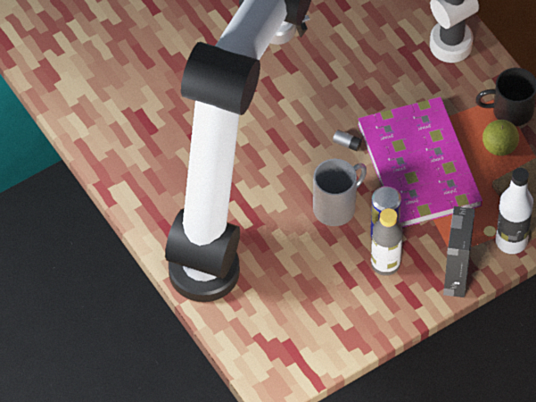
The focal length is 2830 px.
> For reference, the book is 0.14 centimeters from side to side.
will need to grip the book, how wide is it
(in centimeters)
Roughly 17 centimeters. The 0.14 centimeters figure must have the wrong number or unit.
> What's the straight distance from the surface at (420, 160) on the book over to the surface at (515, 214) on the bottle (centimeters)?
Approximately 28 centimeters.
